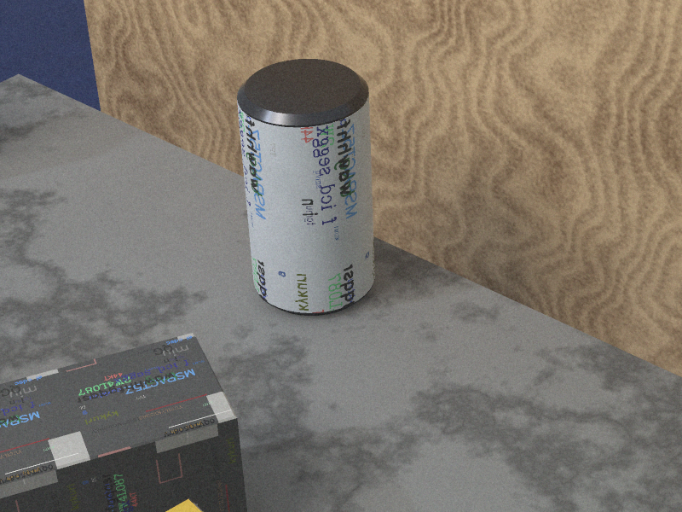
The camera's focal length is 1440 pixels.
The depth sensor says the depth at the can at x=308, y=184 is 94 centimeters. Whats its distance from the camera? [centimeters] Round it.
94 centimeters

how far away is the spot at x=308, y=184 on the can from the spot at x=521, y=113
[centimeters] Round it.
20 centimeters

